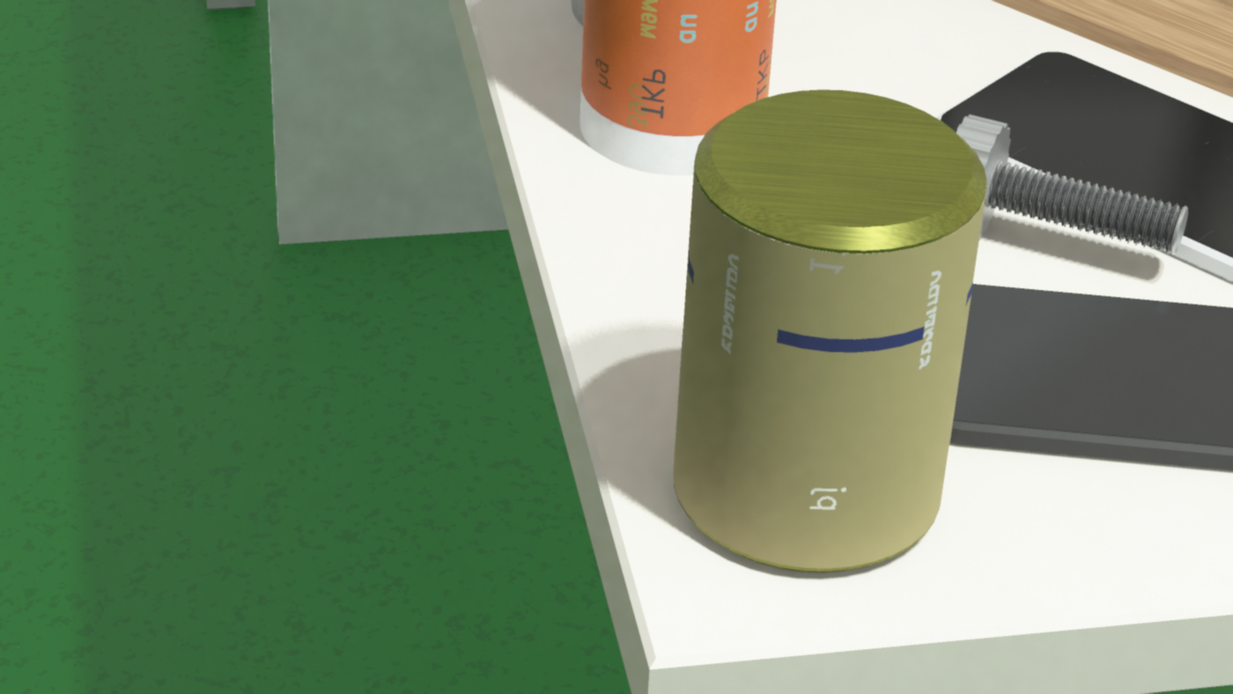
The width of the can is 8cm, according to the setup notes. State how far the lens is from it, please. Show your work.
Actual size = 8.0 cm (given)
Opposite edges: (684, 313), (962, 348)
Apparent size = sqrt((962 - 684)^2 + (348 - 313)^2) = 280 px
Focal length: about 2600 px
Depth = focal length * actual size / apparent size = 2600 * 8.0 / 280 = 74.3 cm
